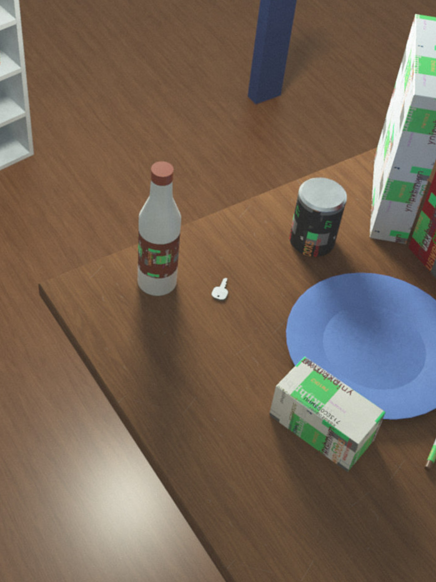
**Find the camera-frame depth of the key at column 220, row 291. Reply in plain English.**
Somewhere near 139.6 cm.

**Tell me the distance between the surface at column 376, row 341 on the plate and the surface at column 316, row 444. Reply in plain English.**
Around 21.2 cm, point to point.

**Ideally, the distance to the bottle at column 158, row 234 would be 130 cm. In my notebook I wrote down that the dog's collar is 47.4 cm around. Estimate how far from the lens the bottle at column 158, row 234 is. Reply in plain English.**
I'd estimate 128.2 cm.

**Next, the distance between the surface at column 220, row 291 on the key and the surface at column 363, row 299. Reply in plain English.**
I get 21.9 cm.

